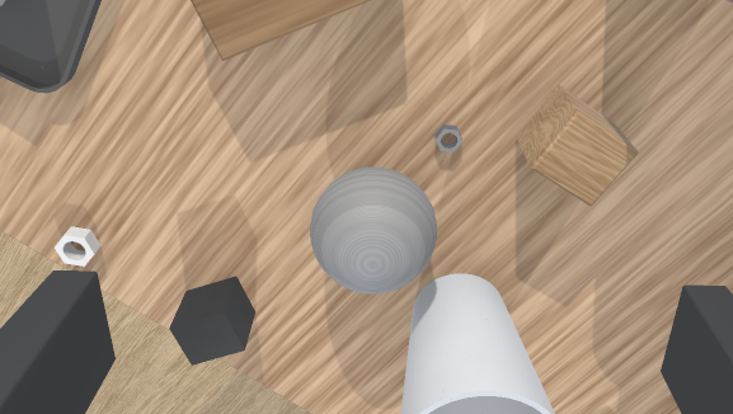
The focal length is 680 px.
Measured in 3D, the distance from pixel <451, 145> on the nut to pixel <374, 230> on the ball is 7.5 centimetres.
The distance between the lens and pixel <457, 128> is 36.7 centimetres.
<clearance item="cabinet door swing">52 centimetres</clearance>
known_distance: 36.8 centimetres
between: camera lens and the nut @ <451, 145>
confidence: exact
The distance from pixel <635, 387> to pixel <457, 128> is 22.6 centimetres.
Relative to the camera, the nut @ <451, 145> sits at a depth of 36.8 centimetres.
